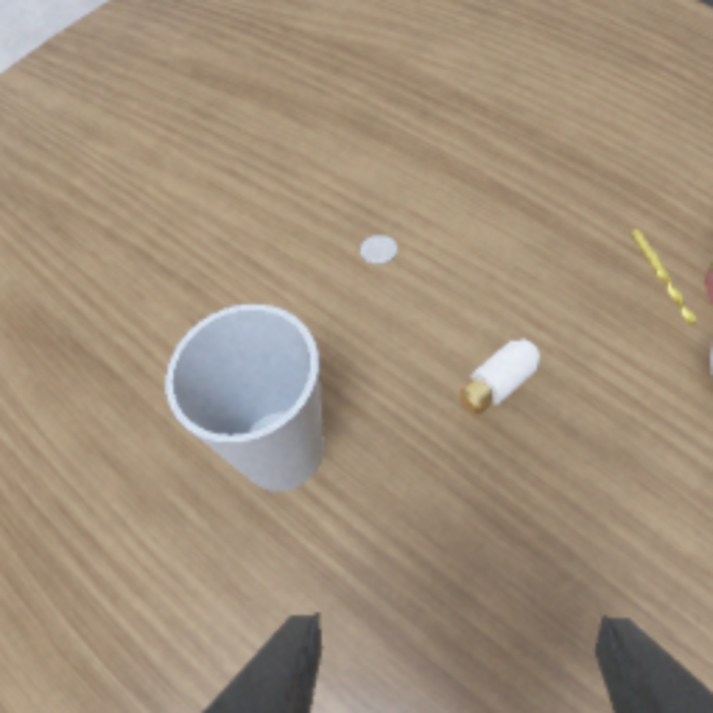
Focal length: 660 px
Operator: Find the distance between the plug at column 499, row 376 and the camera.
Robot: It's 0.342 meters away.
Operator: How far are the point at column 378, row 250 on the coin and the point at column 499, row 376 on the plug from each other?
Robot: It's about 0.127 meters.
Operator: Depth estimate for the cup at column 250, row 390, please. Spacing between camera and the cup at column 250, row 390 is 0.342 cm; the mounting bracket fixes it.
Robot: About 0.342 meters, going by the photo. Is 0.342 cm a typo?
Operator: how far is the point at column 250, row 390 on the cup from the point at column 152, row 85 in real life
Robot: That's roughly 0.373 meters.
